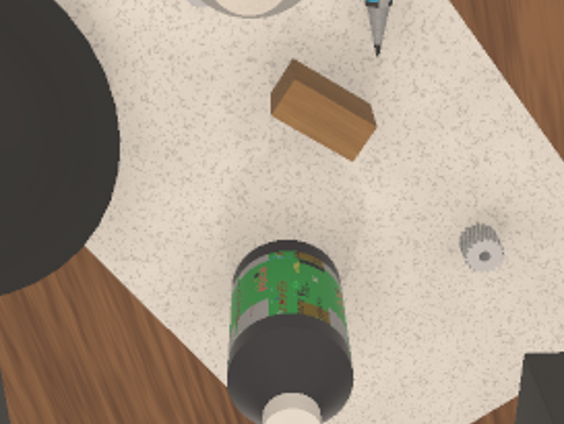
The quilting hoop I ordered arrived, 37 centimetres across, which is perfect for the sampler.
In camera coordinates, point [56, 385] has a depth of 64 centimetres.
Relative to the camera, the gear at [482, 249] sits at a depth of 58 centimetres.
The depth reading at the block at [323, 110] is 52 centimetres.
